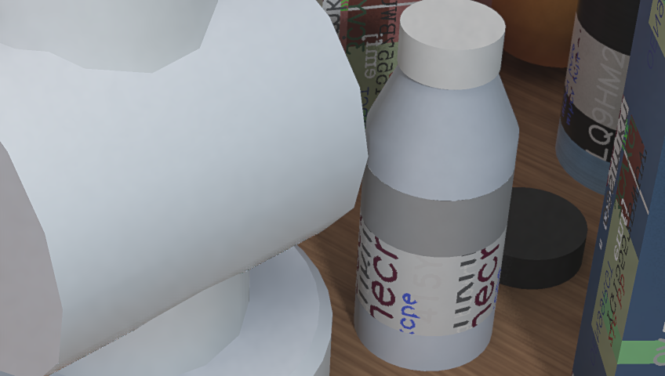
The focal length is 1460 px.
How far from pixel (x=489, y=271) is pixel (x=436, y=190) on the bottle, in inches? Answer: Approximately 1.6 inches
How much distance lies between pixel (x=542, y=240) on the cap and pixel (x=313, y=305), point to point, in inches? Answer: Approximately 4 inches
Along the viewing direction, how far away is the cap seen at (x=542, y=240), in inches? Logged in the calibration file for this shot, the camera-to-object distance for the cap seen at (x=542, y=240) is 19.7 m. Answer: That 19.7 m doesn't fit this picture. I'd estimate 19.7 inches.
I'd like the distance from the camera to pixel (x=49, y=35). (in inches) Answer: Approximately 13.8 inches
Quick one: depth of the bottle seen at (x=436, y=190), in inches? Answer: Approximately 16.6 inches
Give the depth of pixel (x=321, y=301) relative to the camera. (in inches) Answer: Approximately 17.2 inches
